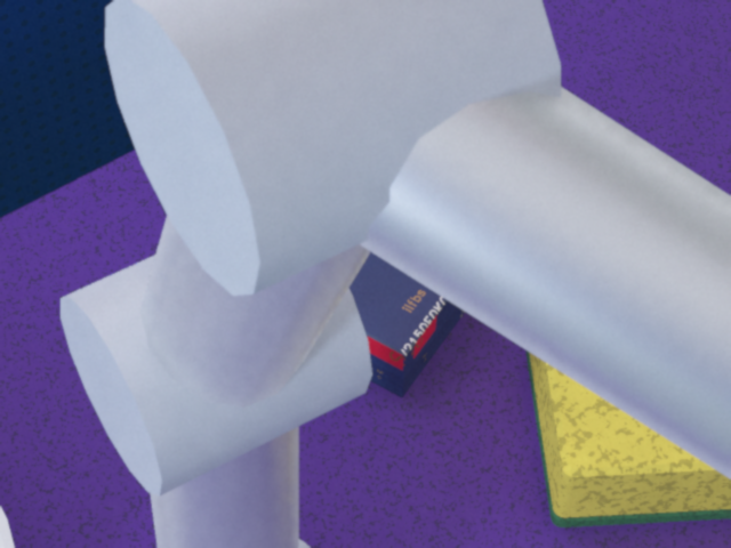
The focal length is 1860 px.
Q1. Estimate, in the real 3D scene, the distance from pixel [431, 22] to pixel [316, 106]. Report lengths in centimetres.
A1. 2 centimeters

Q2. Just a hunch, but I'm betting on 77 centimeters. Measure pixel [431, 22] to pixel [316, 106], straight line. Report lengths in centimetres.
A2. 2 centimeters

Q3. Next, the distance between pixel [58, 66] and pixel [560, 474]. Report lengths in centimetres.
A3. 46 centimeters

